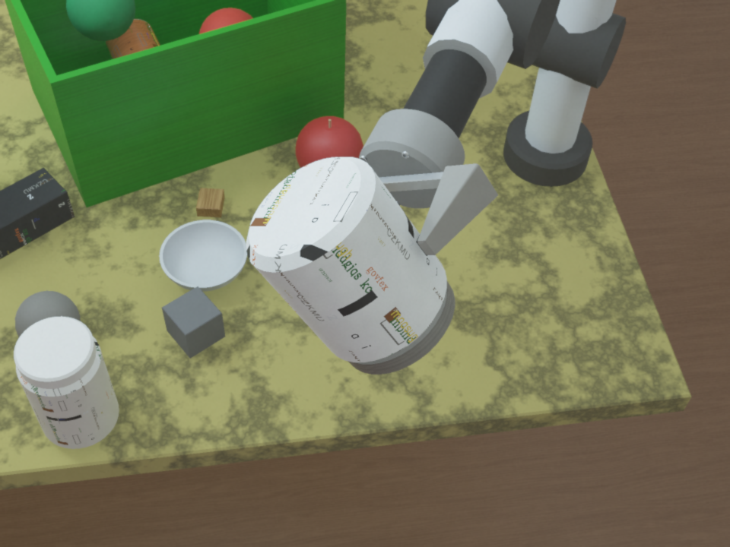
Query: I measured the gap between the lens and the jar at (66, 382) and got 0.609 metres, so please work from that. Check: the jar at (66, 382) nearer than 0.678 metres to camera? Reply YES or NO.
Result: YES
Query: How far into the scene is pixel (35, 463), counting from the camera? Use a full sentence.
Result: Measured from the camera, pixel (35, 463) is 0.666 metres away.
